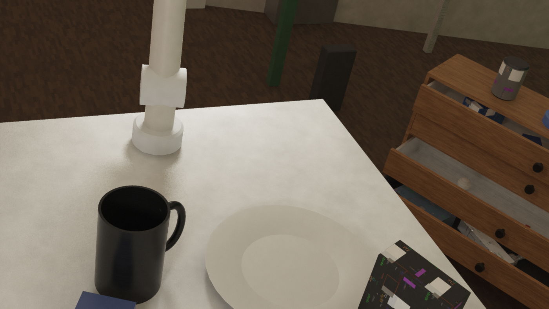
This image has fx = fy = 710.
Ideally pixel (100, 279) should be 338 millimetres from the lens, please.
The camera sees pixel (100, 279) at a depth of 803 millimetres.
